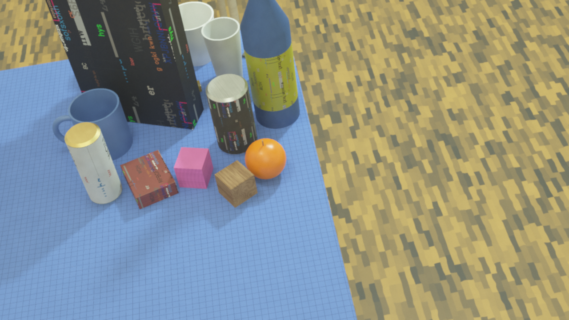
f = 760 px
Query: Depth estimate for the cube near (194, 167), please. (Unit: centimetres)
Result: 116 cm.
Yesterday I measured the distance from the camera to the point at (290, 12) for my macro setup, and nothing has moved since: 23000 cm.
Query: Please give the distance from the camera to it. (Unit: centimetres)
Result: It looks closer to 292 cm, so I'd double-check that 23000 cm.
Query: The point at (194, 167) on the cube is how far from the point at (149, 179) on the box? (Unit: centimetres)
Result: 8 cm.
